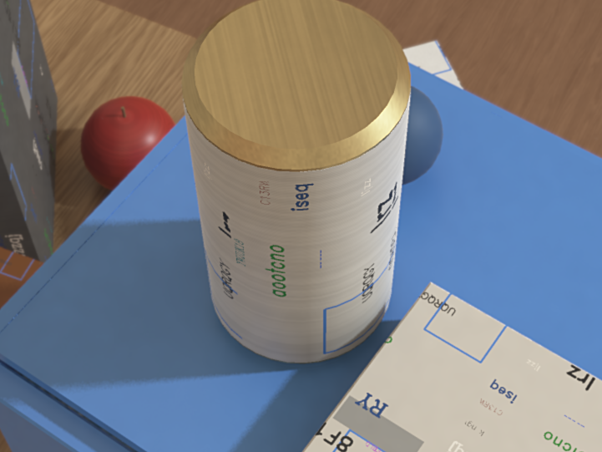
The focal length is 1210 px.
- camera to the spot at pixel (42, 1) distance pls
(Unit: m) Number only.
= 1.098
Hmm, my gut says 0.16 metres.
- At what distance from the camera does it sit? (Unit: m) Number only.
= 1.098
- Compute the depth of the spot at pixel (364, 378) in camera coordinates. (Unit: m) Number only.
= 0.396
